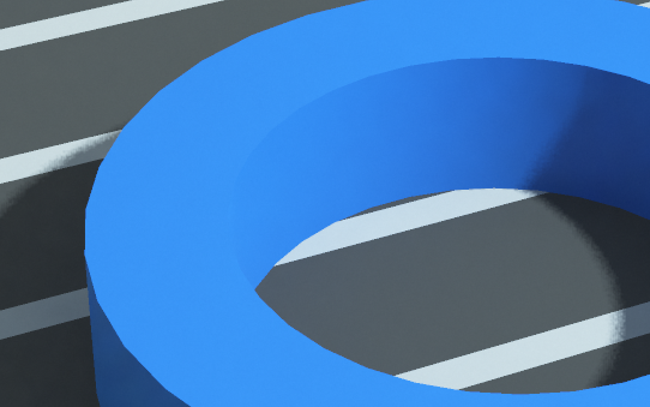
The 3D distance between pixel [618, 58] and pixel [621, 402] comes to 7.8 centimeters.
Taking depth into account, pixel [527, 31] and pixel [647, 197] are 3.1 centimeters apart.
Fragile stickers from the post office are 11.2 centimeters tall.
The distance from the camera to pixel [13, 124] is 39.7 centimeters.
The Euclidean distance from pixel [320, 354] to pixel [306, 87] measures 6 centimeters.
